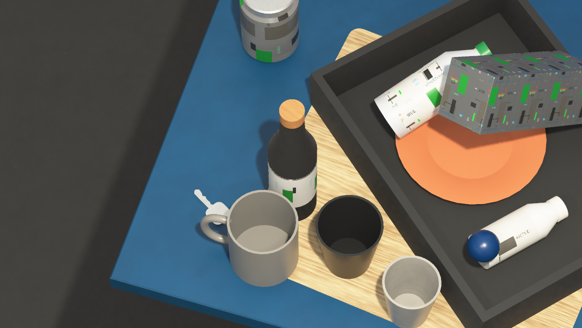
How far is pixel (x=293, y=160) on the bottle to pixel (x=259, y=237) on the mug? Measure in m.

0.16

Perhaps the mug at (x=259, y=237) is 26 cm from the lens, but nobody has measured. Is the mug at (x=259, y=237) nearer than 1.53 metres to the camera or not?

No

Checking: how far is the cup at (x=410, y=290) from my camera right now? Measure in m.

2.26

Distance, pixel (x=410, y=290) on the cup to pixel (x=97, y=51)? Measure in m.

1.44

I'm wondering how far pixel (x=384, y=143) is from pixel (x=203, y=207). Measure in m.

0.25

